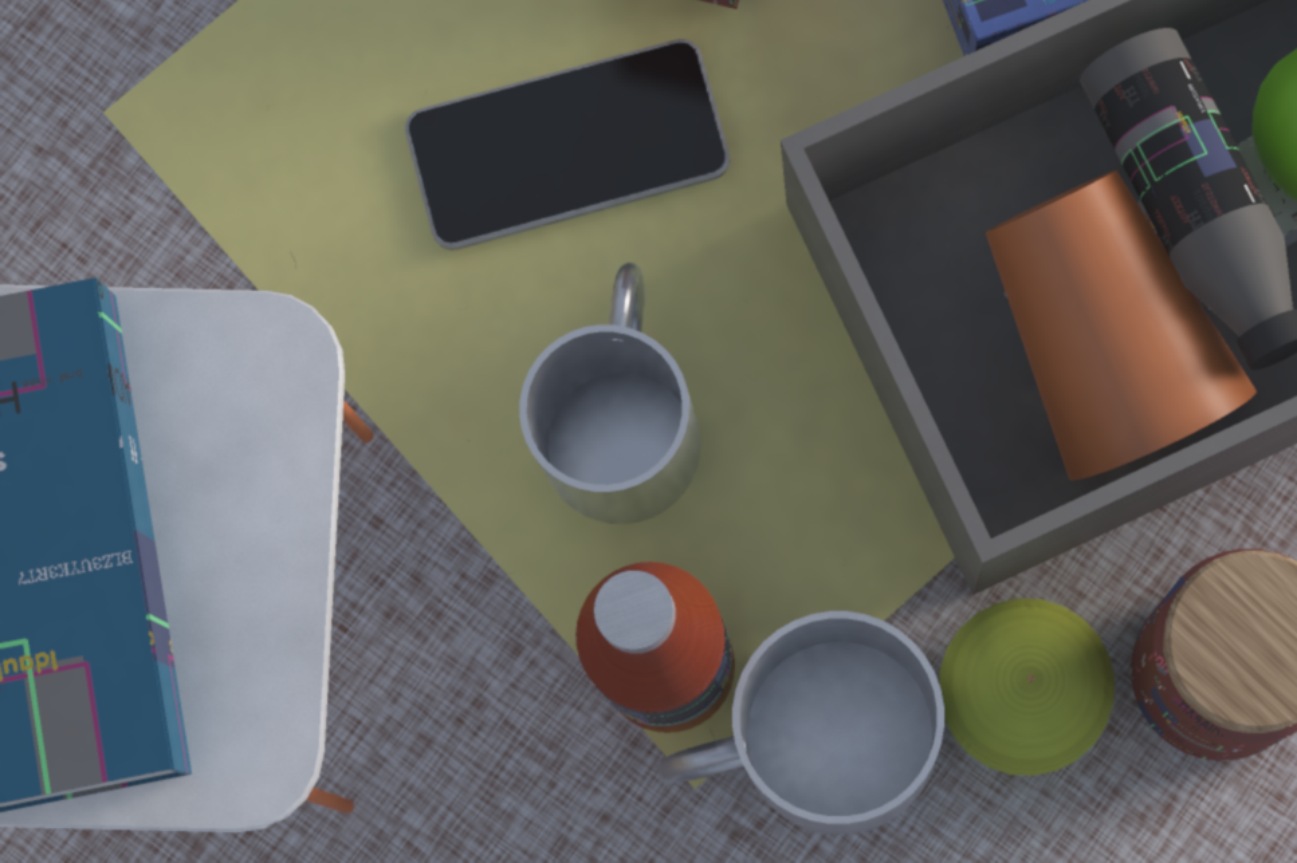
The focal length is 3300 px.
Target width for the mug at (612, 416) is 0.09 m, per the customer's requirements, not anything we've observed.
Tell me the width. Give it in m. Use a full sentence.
The mug at (612, 416) measures 0.07 m across.
